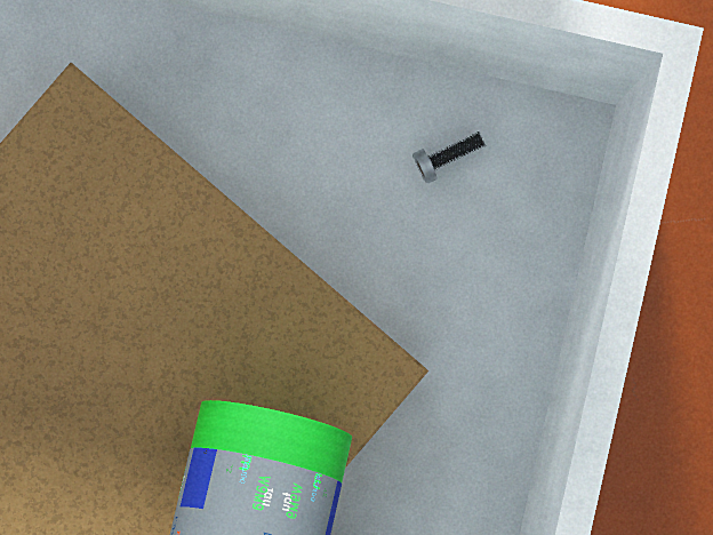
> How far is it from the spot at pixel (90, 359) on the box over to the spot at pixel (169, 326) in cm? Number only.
2.7
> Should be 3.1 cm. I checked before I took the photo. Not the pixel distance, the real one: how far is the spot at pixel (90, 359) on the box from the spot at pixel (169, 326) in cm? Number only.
3.1
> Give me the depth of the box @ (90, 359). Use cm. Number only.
111.6
